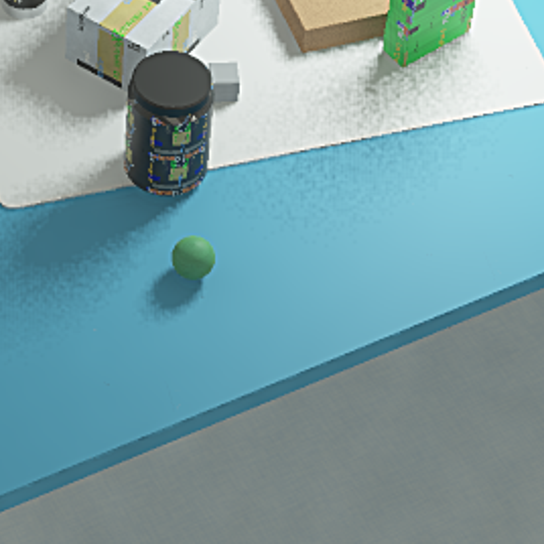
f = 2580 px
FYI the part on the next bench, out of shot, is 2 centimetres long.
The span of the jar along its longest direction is 15 centimetres.
